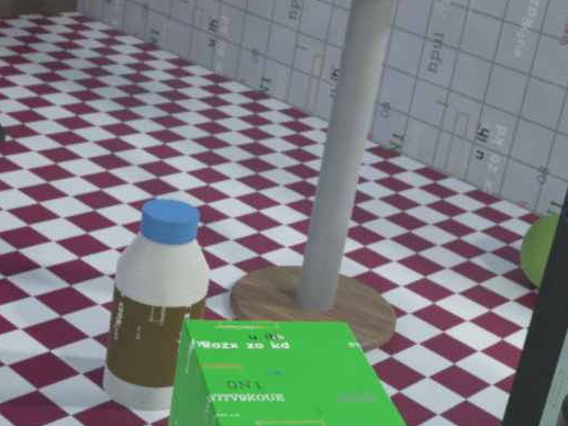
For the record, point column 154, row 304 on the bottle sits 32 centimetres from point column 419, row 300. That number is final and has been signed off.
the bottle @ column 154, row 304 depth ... 70.5 centimetres.
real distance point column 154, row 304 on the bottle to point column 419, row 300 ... 32 centimetres.
